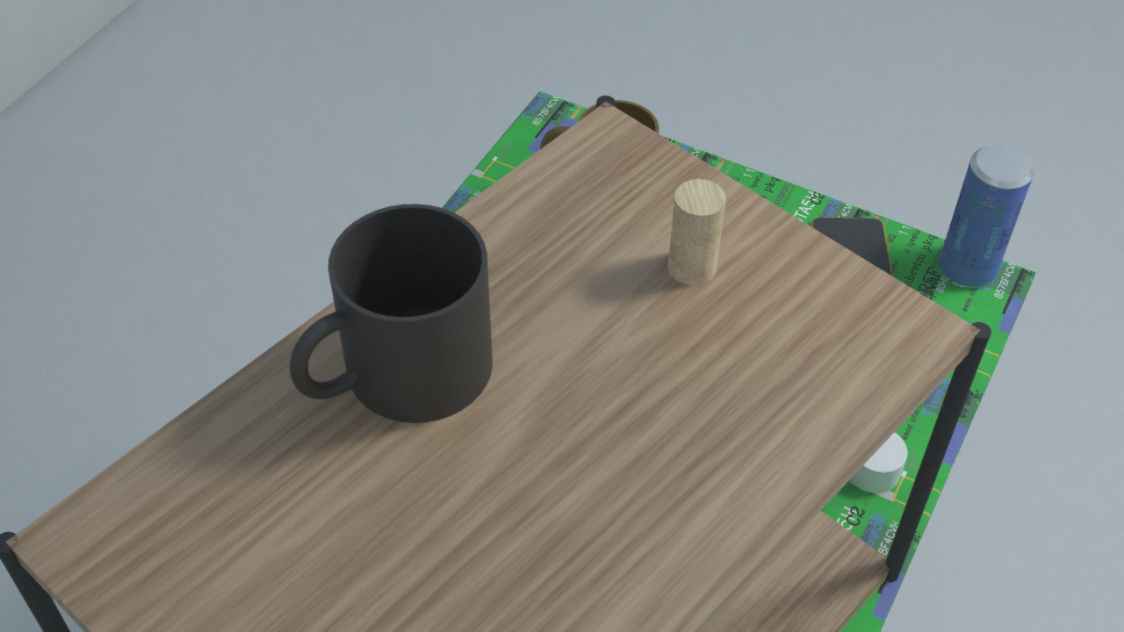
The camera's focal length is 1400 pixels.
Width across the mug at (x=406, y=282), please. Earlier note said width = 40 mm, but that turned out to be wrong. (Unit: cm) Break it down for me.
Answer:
Depth ≈ 76.8 cm
Opposite edges: (332, 291), (490, 333)
Size in pixels = √((490 - 332)² + (333 - 291)²) = 163 px
True size = depth × size in pixels / focal length = 76.8 × 163 / 1400 = 8.9 cm
